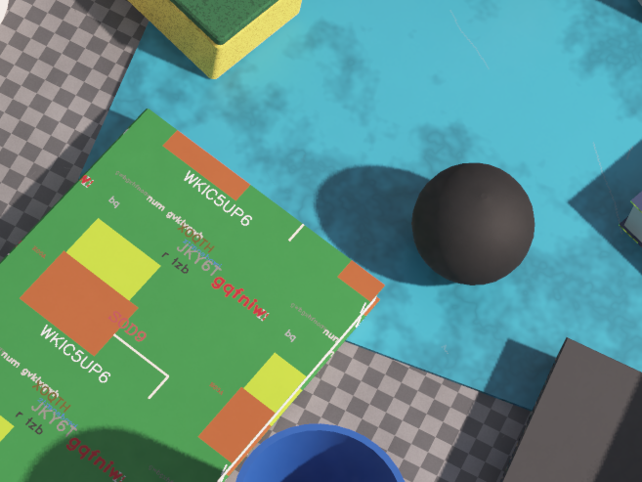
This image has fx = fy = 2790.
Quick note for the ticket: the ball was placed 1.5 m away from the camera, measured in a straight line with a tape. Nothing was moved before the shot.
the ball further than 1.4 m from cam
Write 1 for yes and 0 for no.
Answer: 1
